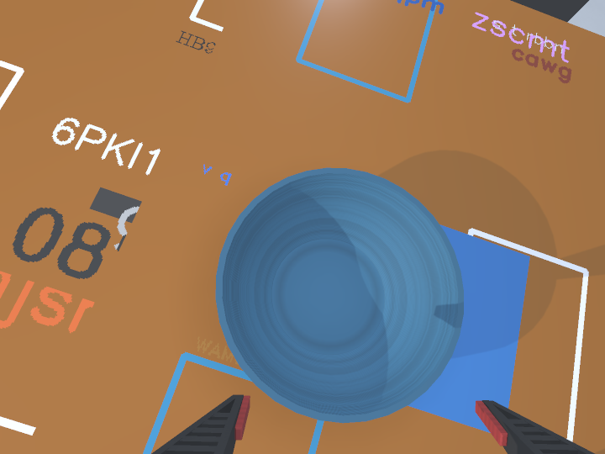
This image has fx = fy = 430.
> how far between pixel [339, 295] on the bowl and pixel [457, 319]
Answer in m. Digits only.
0.063
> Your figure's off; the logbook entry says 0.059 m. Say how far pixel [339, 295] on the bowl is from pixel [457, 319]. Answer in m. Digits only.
0.059
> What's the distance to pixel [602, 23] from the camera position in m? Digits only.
1.51
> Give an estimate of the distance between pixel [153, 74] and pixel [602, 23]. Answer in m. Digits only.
1.82
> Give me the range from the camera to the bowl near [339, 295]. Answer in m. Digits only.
0.223
